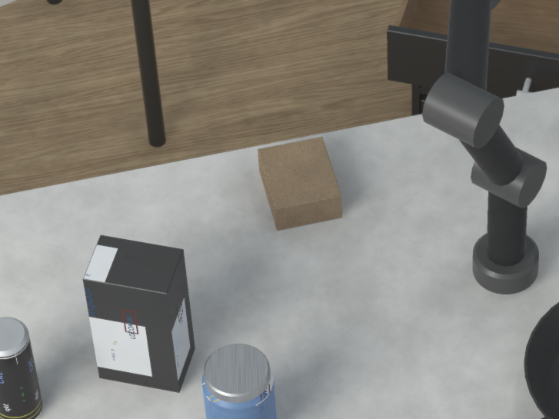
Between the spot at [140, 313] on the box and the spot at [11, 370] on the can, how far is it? 15 cm
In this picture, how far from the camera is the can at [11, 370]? 265 cm
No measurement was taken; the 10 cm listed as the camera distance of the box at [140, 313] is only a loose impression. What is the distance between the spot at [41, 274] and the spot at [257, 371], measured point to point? 36 cm
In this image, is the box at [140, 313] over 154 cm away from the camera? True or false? True
